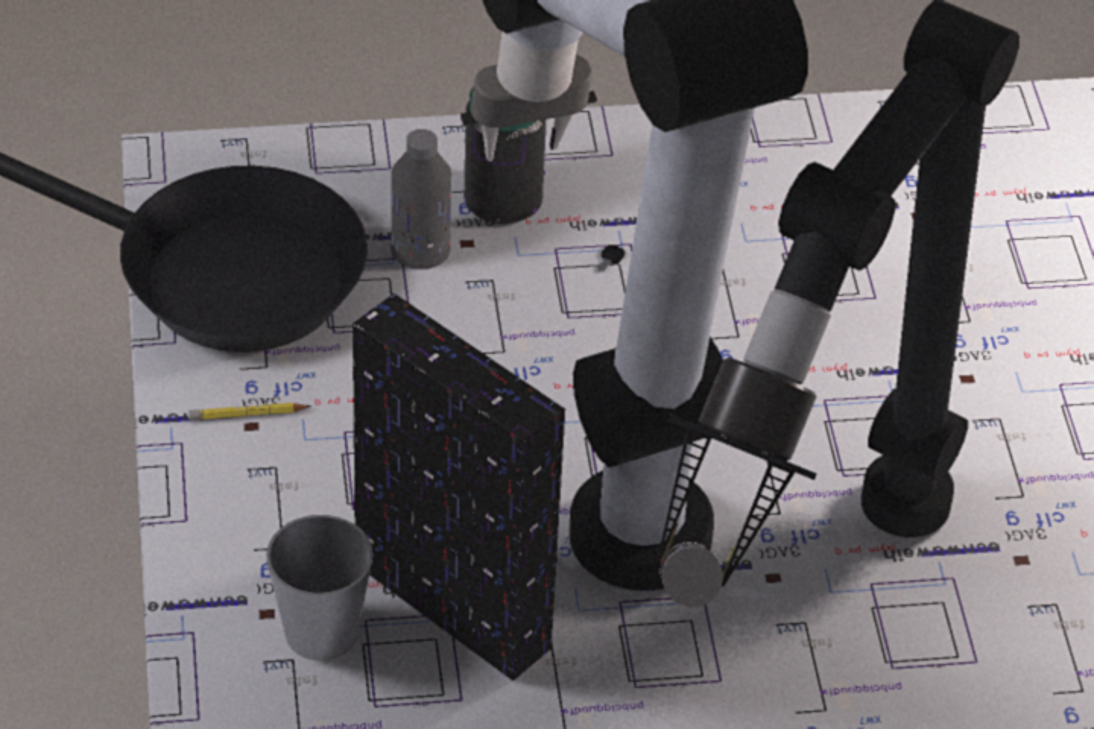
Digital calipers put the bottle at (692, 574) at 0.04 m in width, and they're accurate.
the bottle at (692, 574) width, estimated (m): 0.04
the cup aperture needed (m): 0.07
